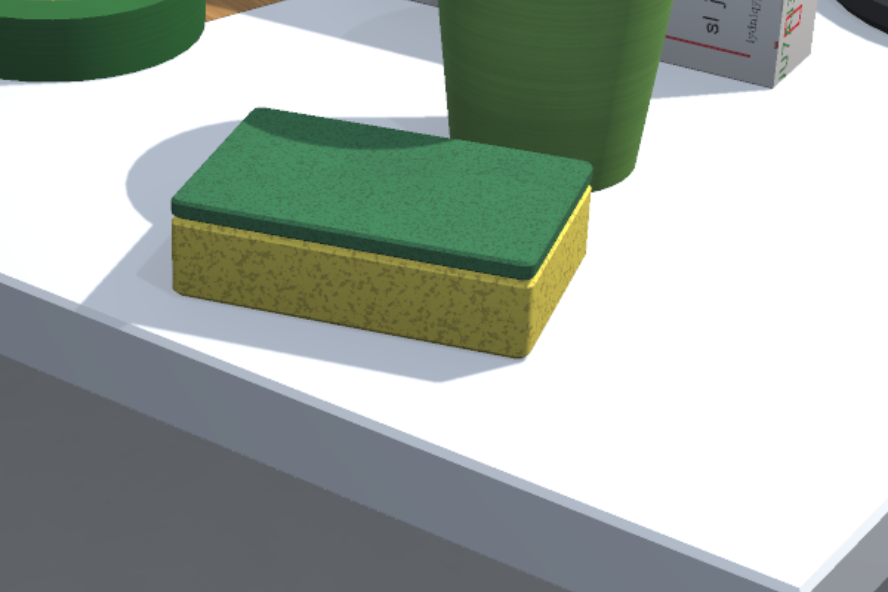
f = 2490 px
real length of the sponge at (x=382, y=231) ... 125 mm
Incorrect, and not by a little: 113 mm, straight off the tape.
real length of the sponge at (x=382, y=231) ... 113 mm
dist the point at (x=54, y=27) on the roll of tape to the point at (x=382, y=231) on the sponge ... 186 mm
